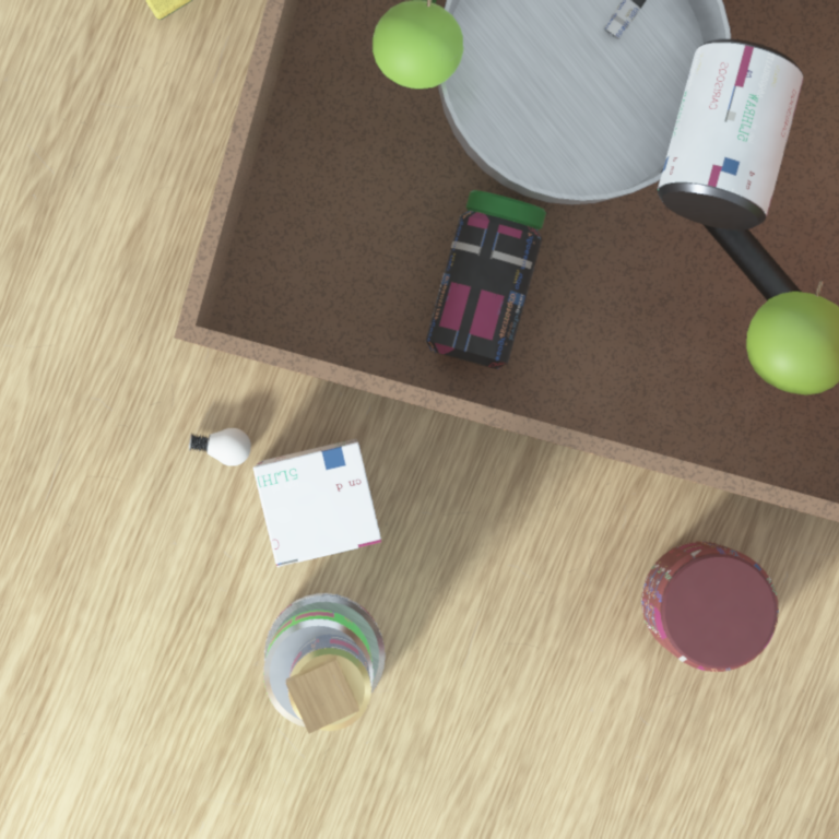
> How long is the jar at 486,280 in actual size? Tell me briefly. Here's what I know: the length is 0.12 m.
0.12 m end to end.
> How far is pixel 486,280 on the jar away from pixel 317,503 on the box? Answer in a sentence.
It comes to 0.23 m.
